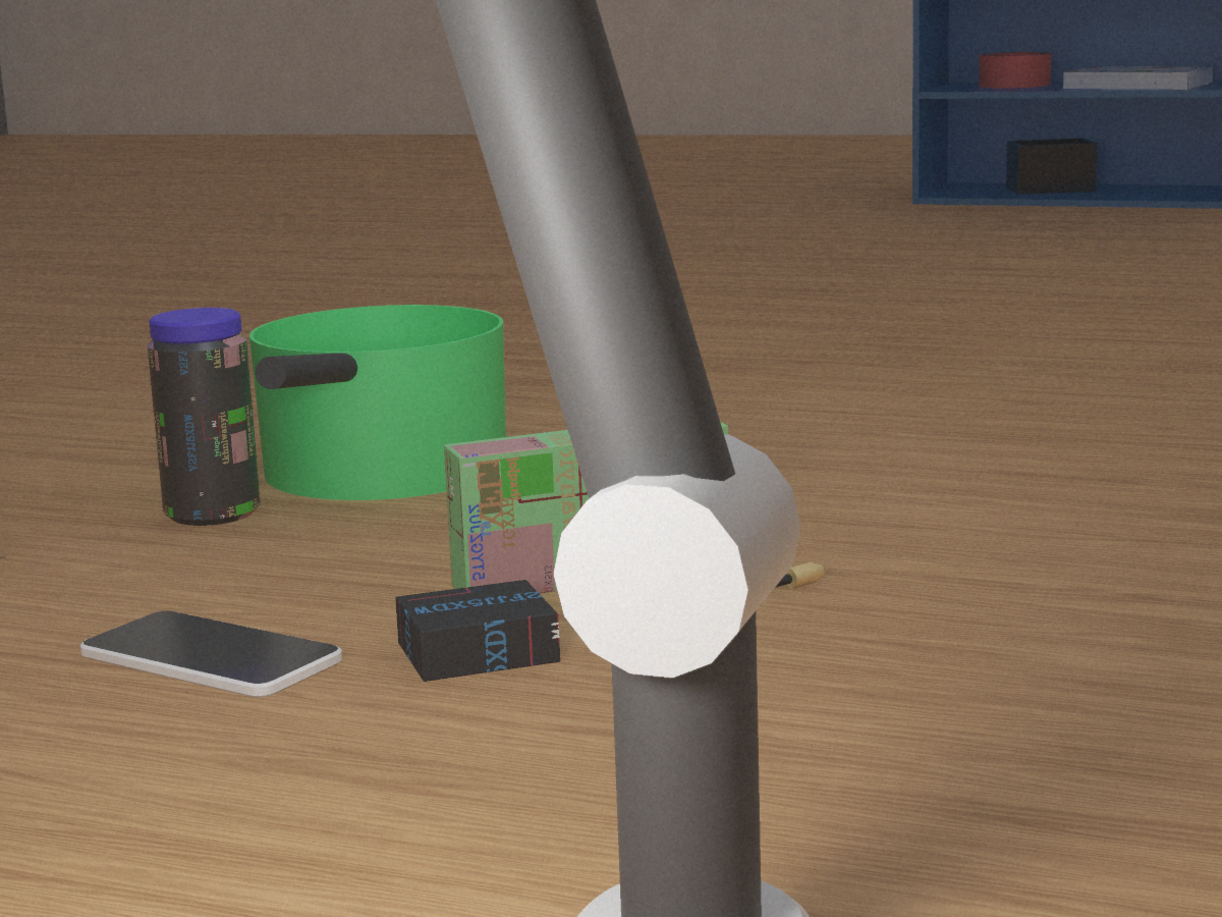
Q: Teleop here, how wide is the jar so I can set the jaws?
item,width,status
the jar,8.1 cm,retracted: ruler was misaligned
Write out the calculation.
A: Depth ≈ 143.0 cm
Opposite edges: (155, 421), (251, 412)
Span in pixels = √((251 - 155)² + (421 - 412)²) = 96 px
Focal length ≈ 1970 px
Real span = depth · span in pixels / focal length = 143.0 · 96 / 1970 = 7.0 cm
